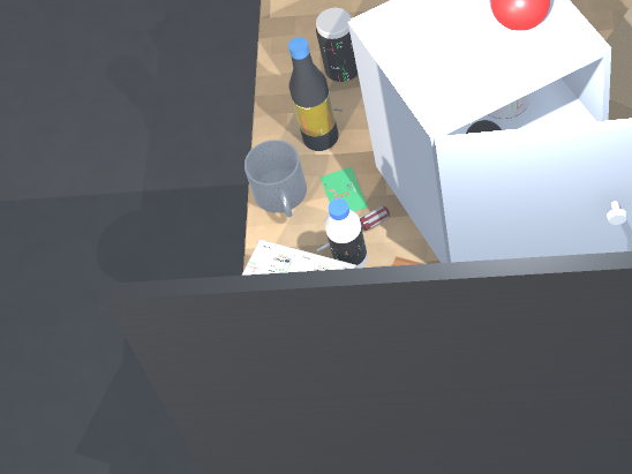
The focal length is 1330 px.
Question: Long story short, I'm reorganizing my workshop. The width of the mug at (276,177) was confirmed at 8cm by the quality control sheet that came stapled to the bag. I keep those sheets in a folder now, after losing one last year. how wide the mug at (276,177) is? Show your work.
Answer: Actual size ≈ 8.0 cm (as stated)
No estimate is needed, so the answer is 8.0 cm.
